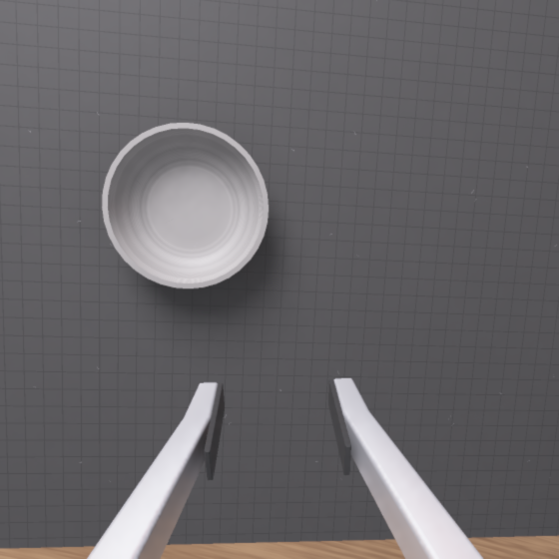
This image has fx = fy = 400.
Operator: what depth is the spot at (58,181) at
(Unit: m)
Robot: 0.242
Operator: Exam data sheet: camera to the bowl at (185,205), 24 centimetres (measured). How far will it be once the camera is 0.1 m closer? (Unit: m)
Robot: 0.14
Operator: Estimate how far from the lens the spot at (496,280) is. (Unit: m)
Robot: 0.268
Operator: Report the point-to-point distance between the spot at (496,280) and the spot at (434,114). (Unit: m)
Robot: 0.116
